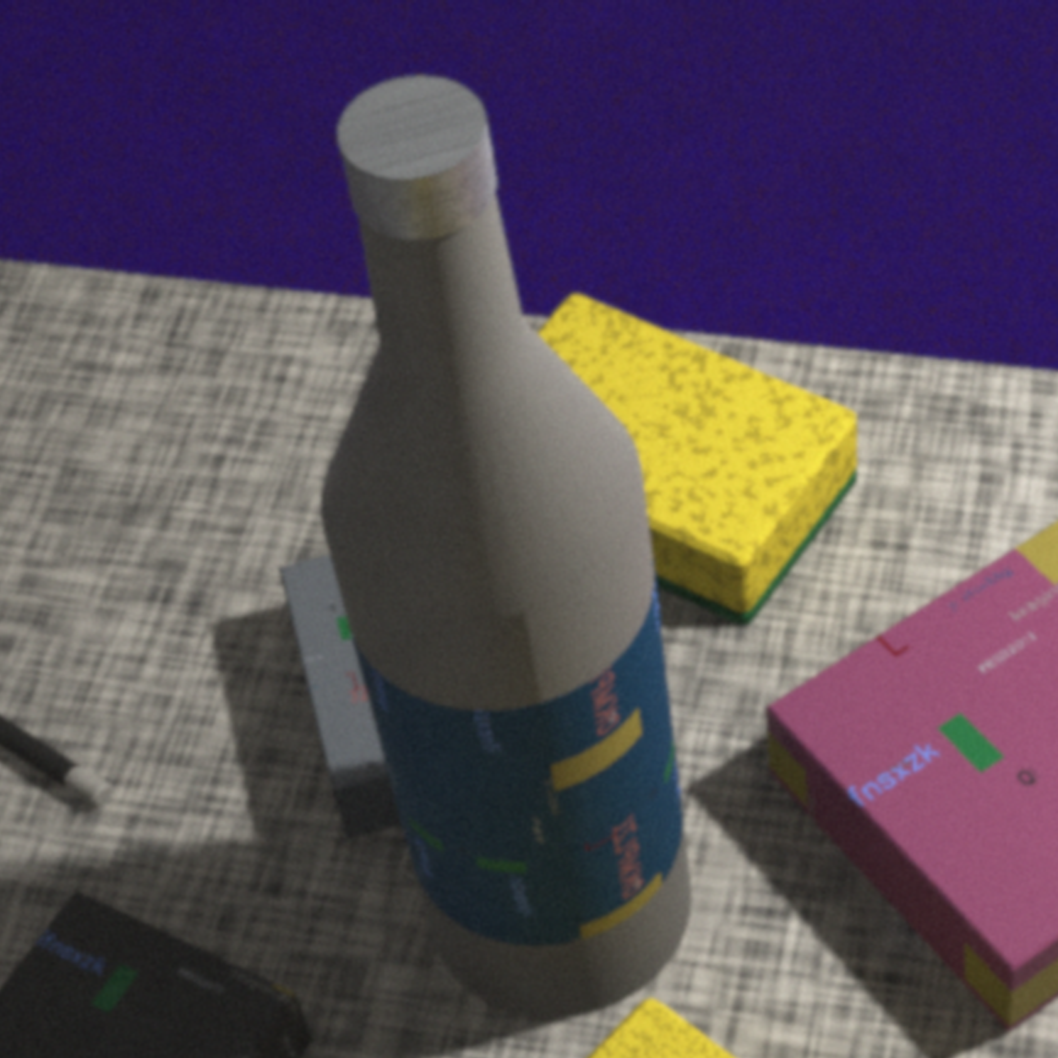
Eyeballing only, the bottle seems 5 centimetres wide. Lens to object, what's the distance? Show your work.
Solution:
Physical size ~ 7.4 cm
Edges: (338, 587), (646, 505)
Size in the image = sqrt((646 - 338)**2 + (587 - 505)**2) = 319 px
Focal length ~ 2750 px
Distance from the camera = focal length * physical size / size in the image = 2750 * 7.4 / 319 = 63.8 cm
